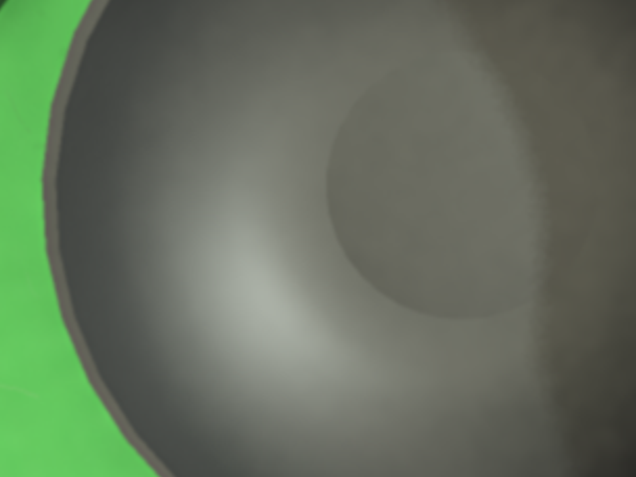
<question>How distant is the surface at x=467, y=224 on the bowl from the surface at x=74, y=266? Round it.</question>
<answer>10 centimeters</answer>
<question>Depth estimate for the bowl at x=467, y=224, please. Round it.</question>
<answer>26 centimeters</answer>
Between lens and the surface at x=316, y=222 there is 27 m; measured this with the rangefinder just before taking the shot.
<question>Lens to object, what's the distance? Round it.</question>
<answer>27 m can't be right. It looks like about 27 centimeters.</answer>
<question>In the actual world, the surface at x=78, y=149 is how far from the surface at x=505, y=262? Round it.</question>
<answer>11 centimeters</answer>
